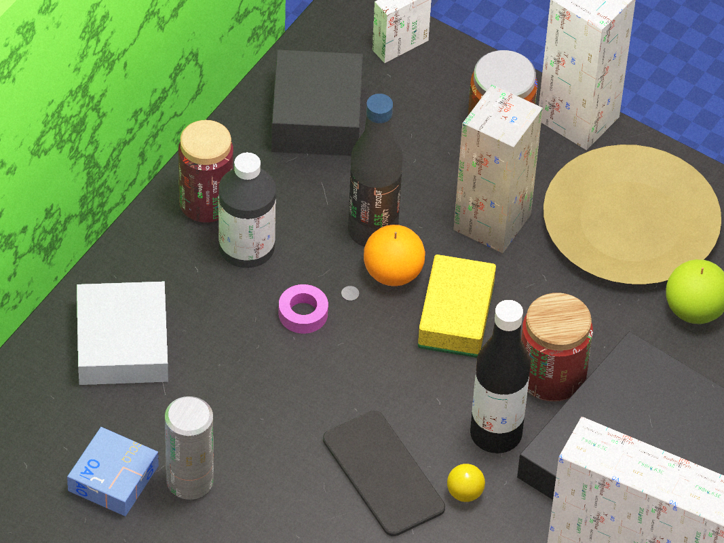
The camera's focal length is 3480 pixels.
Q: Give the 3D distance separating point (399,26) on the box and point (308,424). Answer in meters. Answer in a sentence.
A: Going straight from point (399,26) on the box to point (308,424) covers 0.57 meters.
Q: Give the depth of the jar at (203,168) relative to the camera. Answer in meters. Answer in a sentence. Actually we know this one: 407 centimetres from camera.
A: In camera coordinates, the jar at (203,168) has a depth of 4.07 meters.
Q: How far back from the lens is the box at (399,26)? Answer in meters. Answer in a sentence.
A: Seen from the camera, the box at (399,26) lies at a depth of 4.28 meters.
